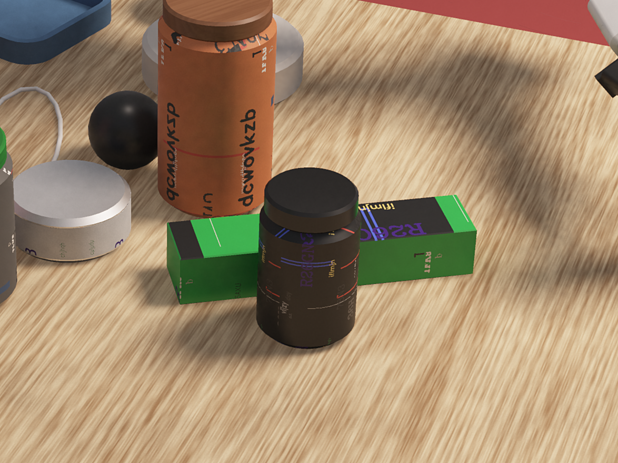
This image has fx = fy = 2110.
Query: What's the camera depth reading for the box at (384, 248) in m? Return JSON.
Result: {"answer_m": 1.4}
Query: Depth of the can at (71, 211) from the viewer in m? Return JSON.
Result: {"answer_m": 1.4}
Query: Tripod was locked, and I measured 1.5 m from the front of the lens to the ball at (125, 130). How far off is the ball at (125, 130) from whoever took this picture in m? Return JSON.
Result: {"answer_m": 1.5}
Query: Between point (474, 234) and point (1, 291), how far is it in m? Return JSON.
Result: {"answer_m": 0.3}
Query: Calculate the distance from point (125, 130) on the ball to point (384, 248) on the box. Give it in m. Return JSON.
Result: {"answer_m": 0.2}
